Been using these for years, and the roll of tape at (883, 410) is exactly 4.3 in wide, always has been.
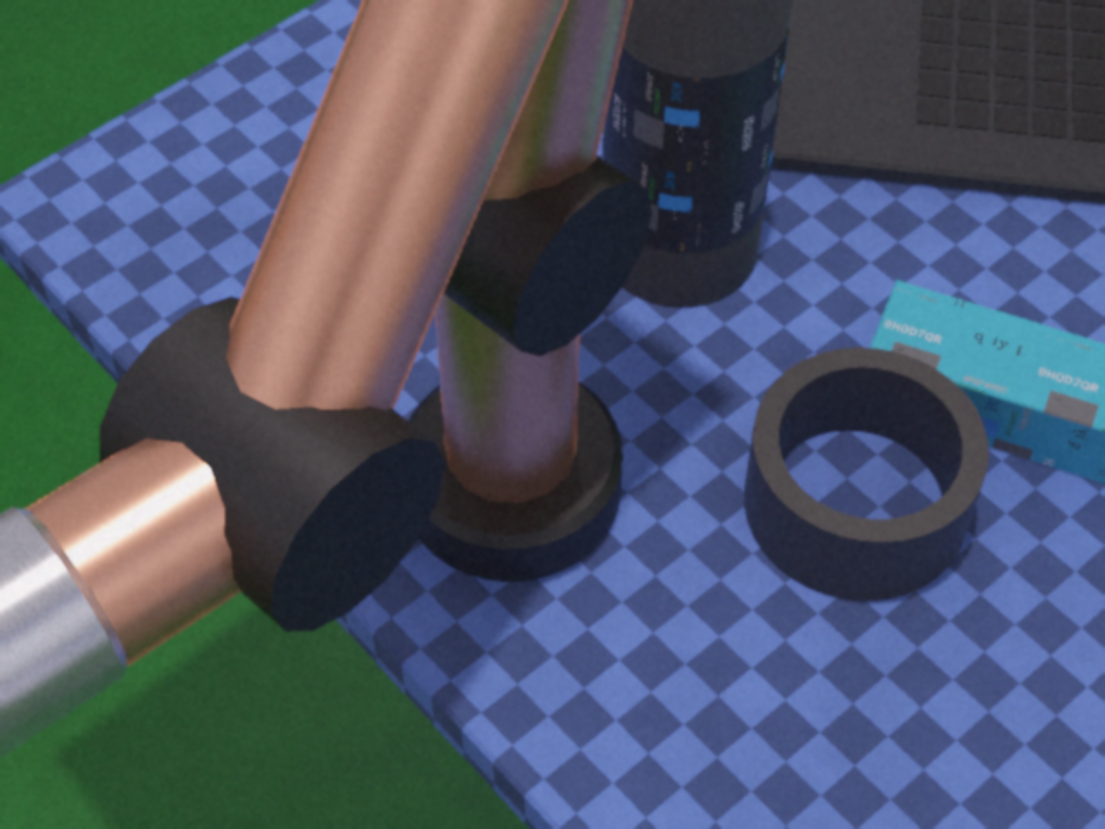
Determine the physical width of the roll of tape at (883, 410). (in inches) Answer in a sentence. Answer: I'll go with the given 4.3 in.
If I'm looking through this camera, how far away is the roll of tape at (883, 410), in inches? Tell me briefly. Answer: 39.3 in.
